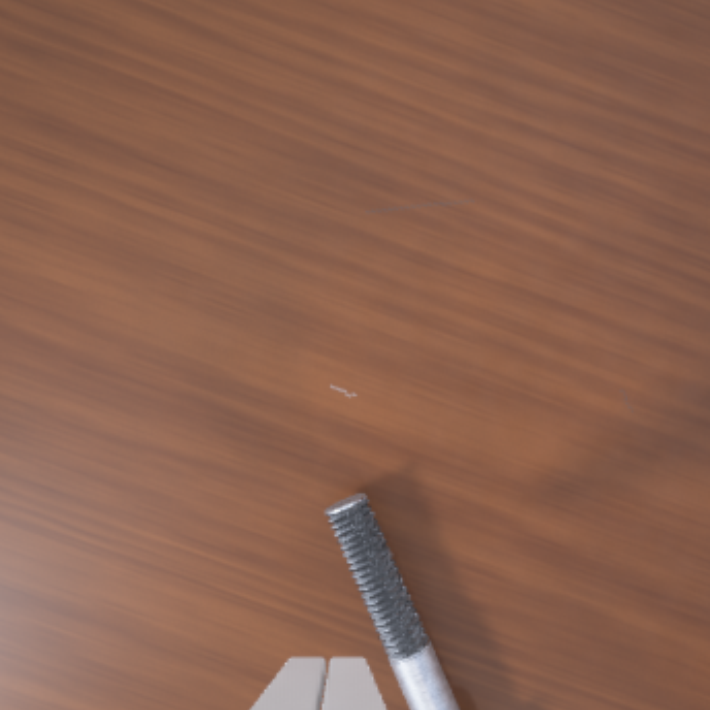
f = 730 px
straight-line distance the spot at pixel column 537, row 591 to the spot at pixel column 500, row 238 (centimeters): 9.5
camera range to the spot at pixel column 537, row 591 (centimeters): 19.3
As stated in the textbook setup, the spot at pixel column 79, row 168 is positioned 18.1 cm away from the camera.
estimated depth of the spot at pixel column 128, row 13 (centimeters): 18.1
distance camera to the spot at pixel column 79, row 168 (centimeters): 18.1
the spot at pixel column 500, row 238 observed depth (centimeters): 17.8
